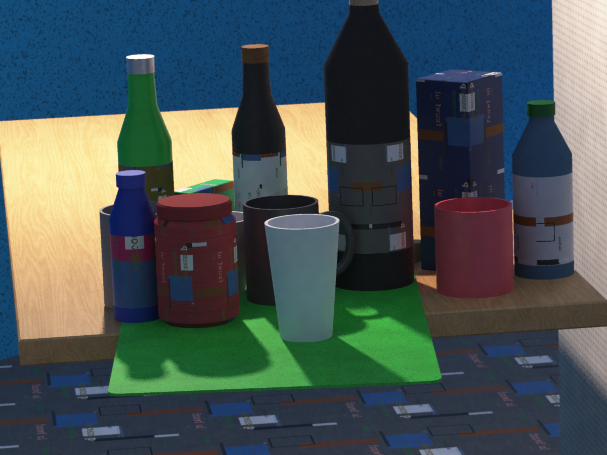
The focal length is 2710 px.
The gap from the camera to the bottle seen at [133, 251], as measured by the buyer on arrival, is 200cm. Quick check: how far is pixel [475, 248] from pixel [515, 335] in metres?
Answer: 2.54 m
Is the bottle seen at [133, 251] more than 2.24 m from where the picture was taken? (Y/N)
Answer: N
